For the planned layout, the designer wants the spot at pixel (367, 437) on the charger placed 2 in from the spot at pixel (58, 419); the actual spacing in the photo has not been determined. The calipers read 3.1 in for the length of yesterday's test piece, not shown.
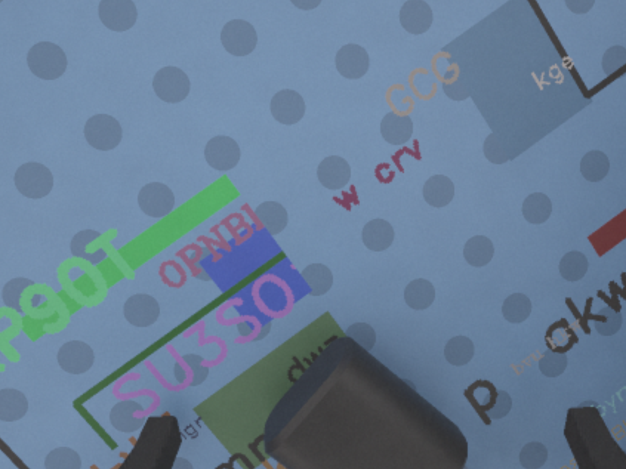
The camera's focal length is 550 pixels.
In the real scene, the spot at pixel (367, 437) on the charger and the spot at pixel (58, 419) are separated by 2.4 in, point to point.
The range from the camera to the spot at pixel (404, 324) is 4.4 in.
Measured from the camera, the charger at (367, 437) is 3.8 in away.
